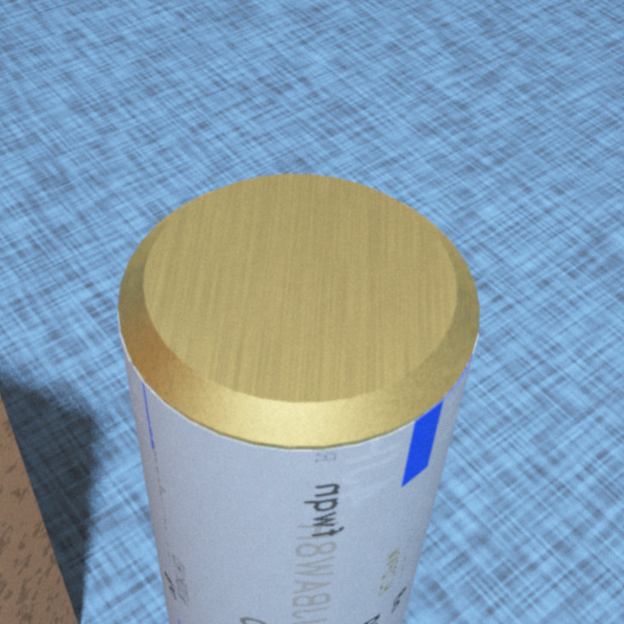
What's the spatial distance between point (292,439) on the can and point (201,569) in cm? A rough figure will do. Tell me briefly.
Approximately 5 cm.
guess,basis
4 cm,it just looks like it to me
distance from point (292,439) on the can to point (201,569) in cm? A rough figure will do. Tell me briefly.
5 cm
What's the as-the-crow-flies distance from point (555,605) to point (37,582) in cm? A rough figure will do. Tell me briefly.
approx 13 cm
